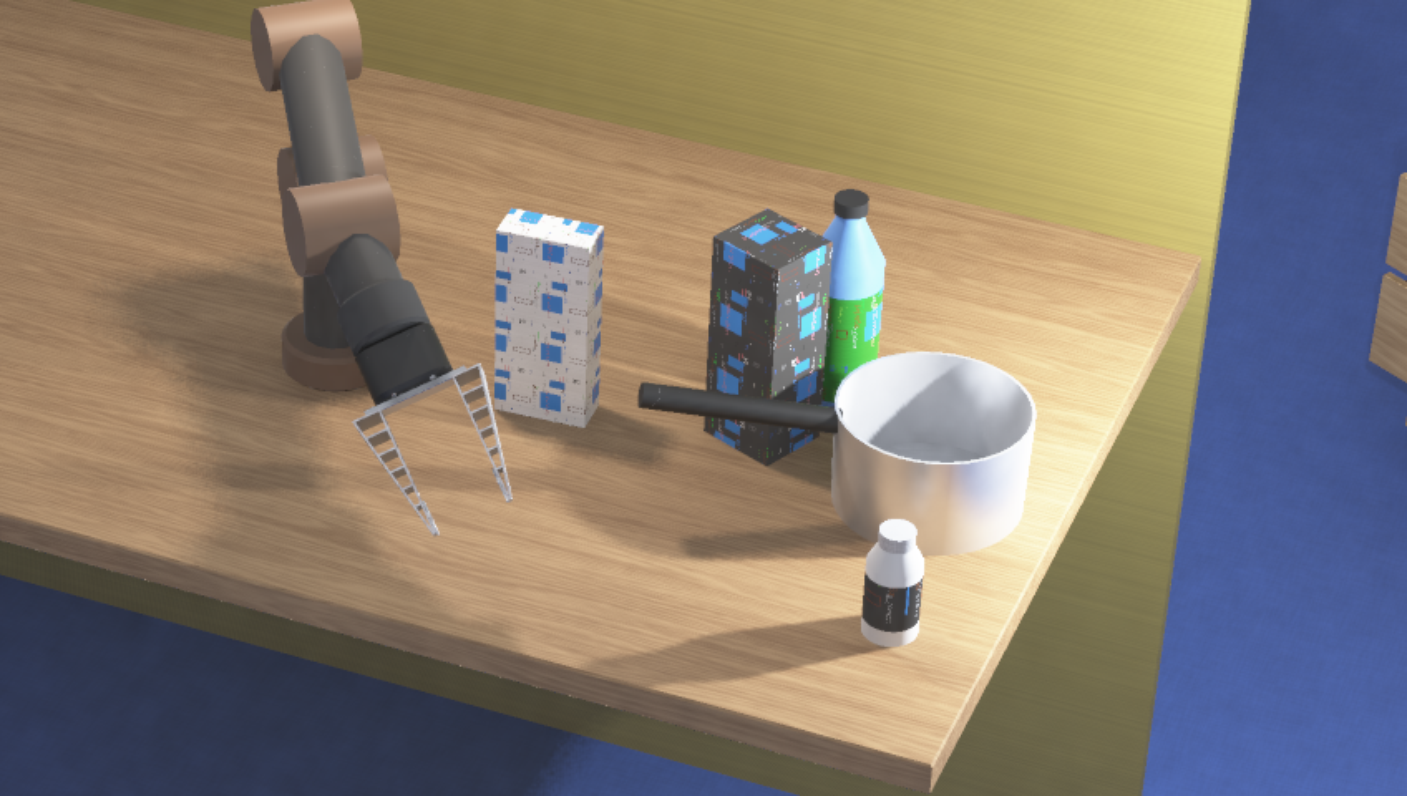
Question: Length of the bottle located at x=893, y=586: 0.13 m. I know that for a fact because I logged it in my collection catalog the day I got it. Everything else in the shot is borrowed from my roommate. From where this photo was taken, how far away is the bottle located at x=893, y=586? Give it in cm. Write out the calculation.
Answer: Real size ≈ 13.0 cm, as given
Opposite edges: (888, 646), (898, 520)
Size in the image = √((898 - 888)² + (646 - 520)²) = 126 px
Focal length ≈ 3680 px
Depth = focal length · real size / size in the image = 3680 · 13.0 / 126 = 379.7 cm
